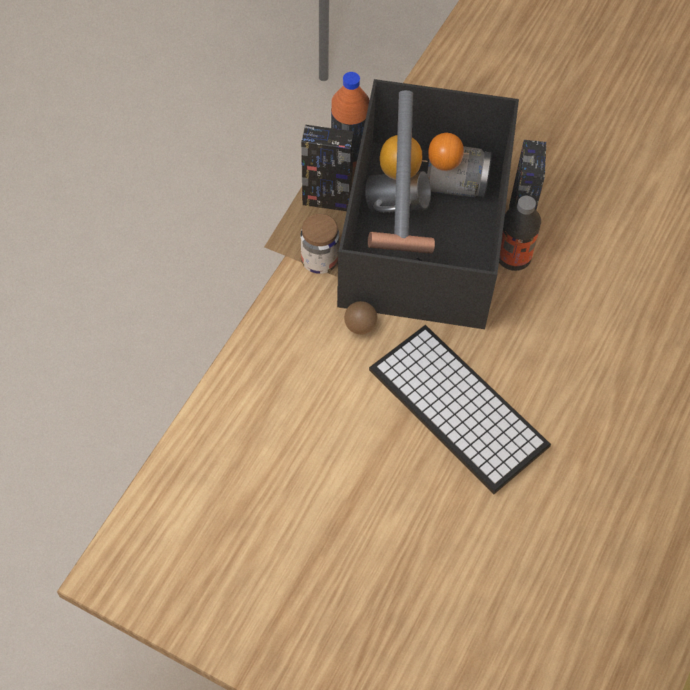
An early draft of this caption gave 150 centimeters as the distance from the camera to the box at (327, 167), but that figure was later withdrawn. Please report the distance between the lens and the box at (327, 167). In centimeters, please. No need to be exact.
212 centimeters or so.
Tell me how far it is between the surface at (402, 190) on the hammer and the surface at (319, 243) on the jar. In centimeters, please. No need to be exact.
They're about 17 centimeters apart.
